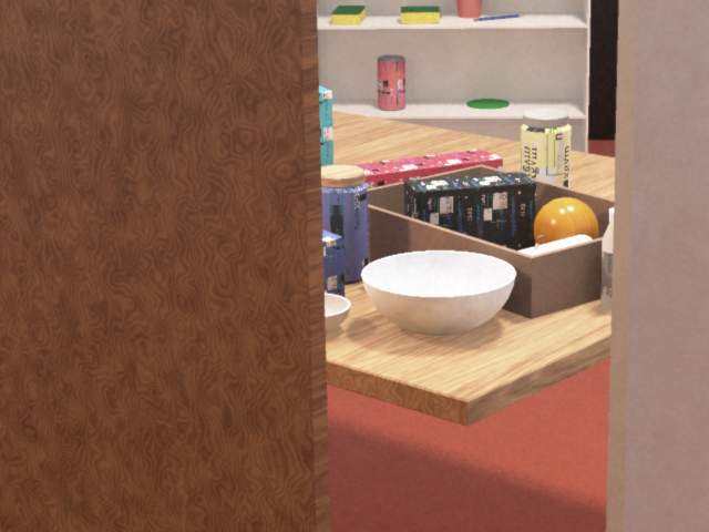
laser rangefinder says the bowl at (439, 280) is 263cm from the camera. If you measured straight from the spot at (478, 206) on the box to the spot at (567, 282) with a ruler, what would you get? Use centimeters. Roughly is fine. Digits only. 29
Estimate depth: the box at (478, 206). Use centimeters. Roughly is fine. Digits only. 283
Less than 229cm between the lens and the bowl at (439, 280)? no
